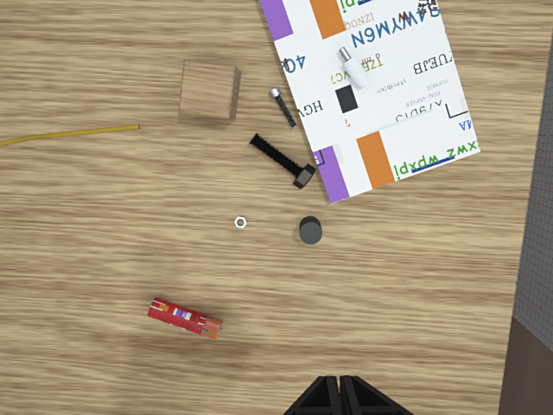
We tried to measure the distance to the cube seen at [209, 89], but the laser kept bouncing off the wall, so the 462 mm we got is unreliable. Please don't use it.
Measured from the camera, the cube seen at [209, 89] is 332 mm away.
